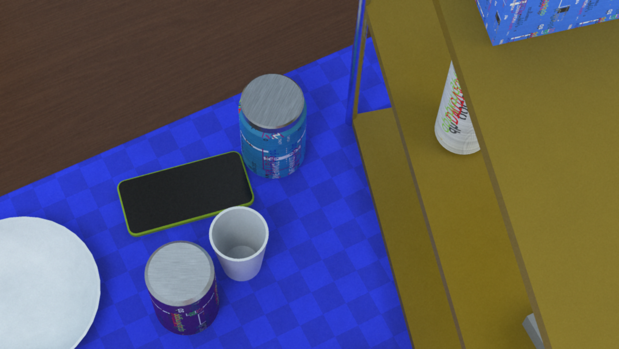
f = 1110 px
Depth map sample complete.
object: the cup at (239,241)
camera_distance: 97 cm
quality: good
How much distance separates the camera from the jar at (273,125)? 92.2 cm.
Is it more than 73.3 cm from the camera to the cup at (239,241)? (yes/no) Yes.
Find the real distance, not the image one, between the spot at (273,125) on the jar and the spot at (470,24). 31.9 cm.
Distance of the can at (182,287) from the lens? 87.5 cm.
